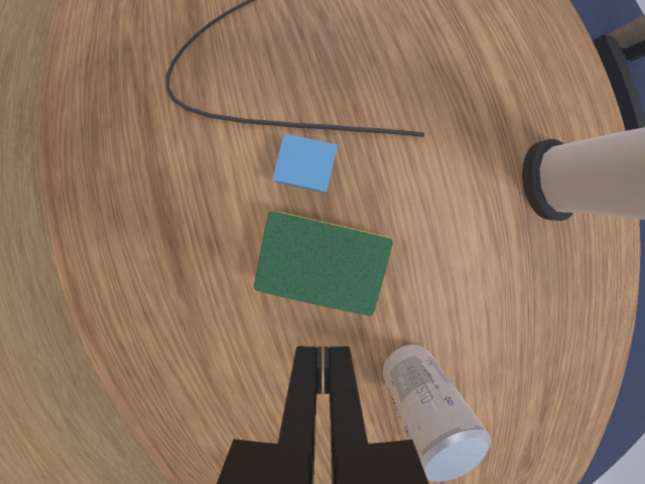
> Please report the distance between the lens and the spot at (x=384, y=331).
0.254 m
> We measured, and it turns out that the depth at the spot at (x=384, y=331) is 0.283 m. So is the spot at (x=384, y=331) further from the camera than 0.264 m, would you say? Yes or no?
yes
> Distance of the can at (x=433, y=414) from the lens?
0.168 m
